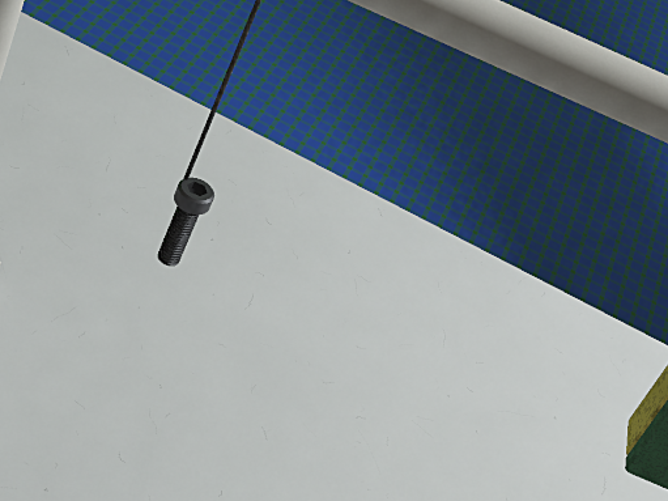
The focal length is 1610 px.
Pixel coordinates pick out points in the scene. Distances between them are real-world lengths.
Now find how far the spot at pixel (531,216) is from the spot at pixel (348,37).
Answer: 418 mm
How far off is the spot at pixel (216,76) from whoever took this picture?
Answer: 2267 mm
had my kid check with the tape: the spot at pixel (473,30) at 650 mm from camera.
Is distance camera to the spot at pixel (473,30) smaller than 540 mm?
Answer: no
